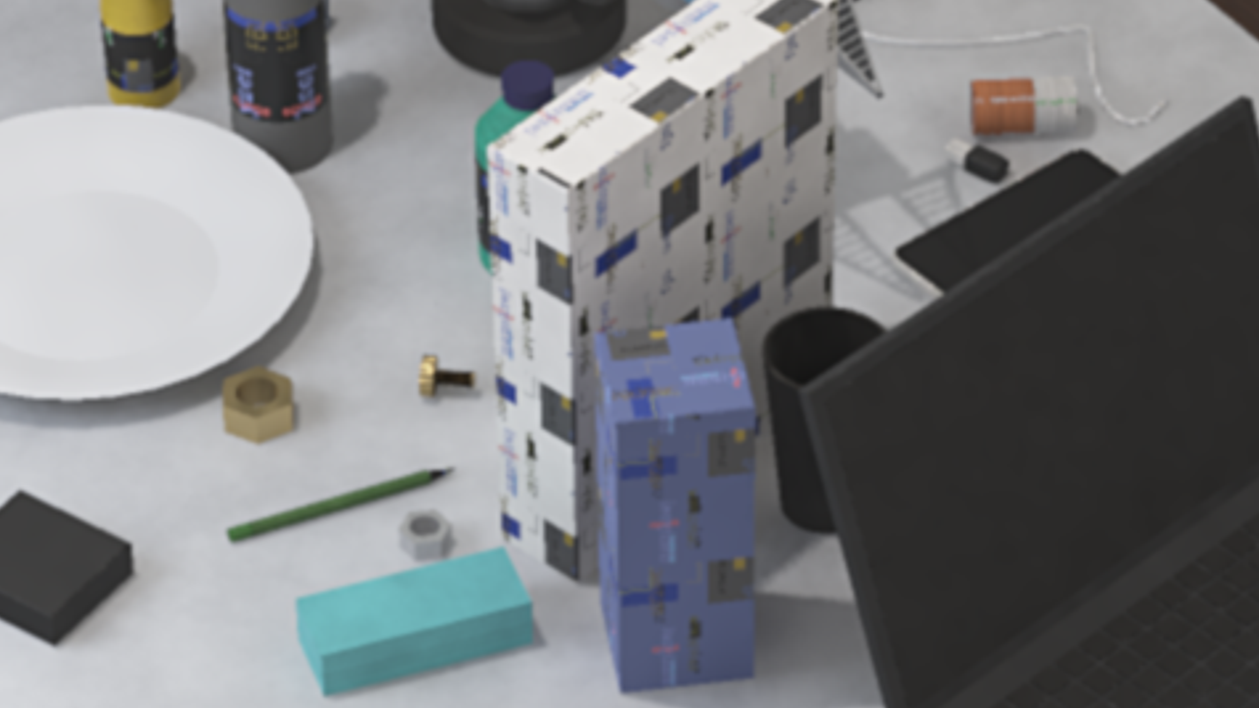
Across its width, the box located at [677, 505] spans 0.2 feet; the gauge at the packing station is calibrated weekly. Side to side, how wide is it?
0.2 feet
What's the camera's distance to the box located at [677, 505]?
7.4 feet
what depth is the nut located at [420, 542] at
7.8 feet
